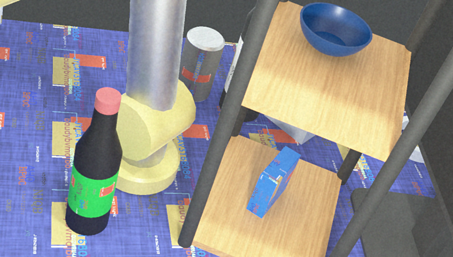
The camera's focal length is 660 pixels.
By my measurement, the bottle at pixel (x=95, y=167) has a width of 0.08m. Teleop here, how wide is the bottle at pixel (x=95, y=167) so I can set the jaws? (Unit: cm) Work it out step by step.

Real size ~ 8.0 cm (given)
So the width is 8.0 cm.
